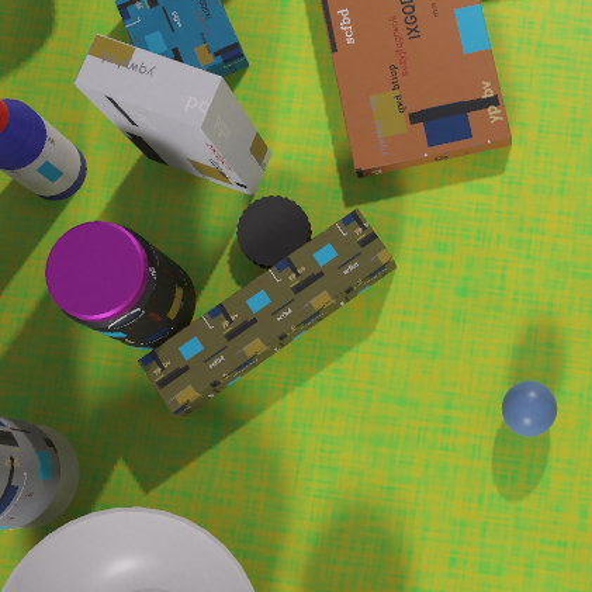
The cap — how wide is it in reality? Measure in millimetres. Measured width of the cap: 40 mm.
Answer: 40 mm
